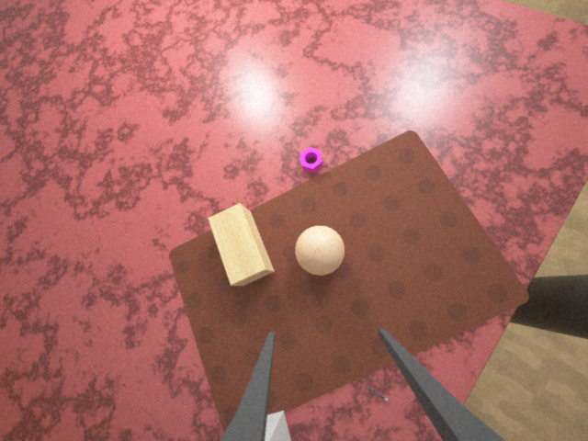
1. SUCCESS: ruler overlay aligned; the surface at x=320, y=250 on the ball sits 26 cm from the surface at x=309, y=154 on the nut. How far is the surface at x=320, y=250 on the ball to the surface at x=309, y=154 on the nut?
26 cm, going by the figure you gave.
